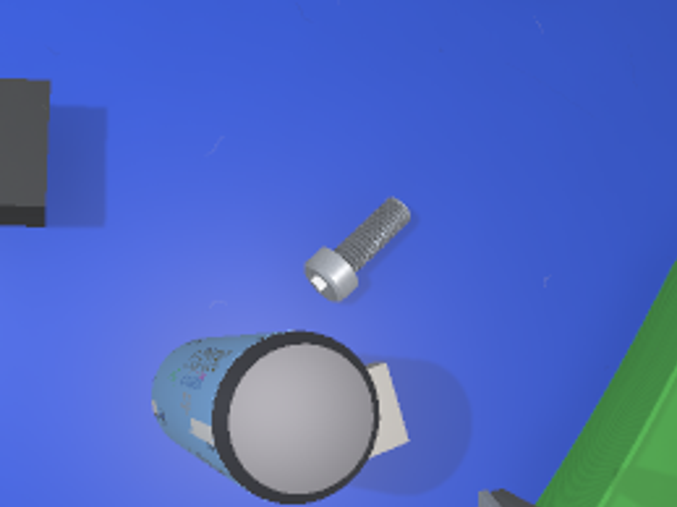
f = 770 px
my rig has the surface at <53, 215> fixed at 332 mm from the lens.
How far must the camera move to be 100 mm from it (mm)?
Going by the figure you gave, it's 232 mm.

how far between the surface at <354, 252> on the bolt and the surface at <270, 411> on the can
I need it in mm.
I get 152 mm.

